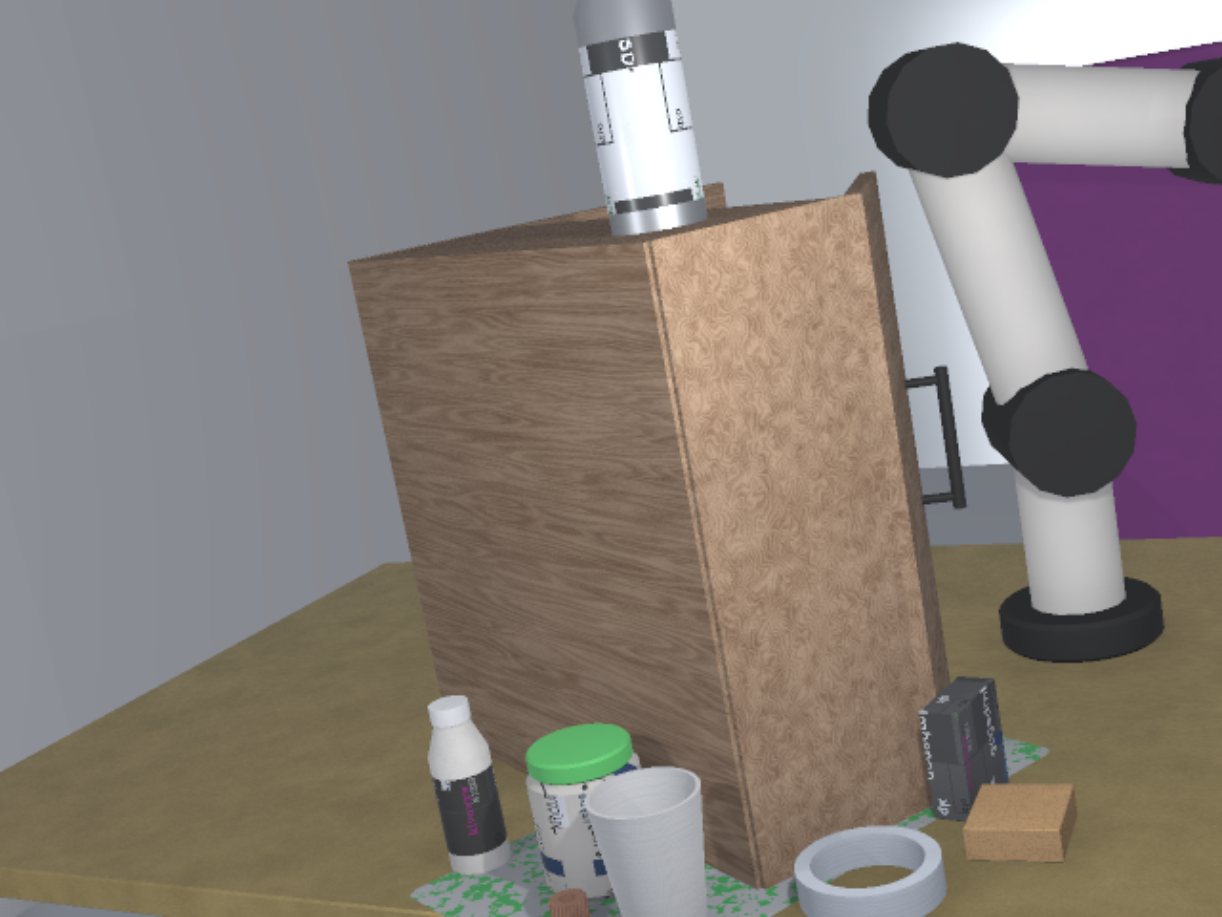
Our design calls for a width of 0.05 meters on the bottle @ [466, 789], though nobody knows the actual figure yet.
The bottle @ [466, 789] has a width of 0.044 meters.
